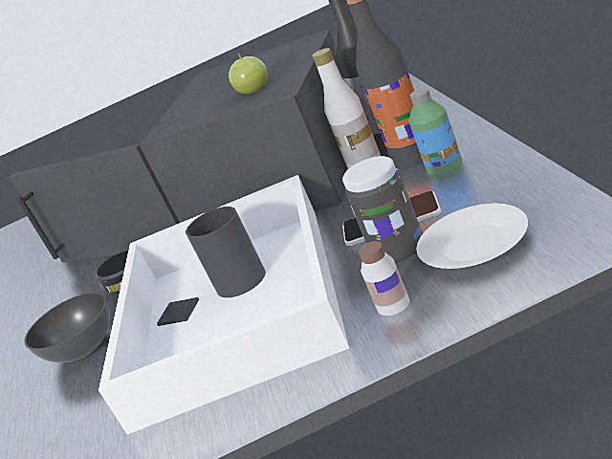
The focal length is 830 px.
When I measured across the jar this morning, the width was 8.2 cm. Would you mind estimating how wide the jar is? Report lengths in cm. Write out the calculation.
Actual size = 8.2 cm, as given
Answer: 8.2 cm
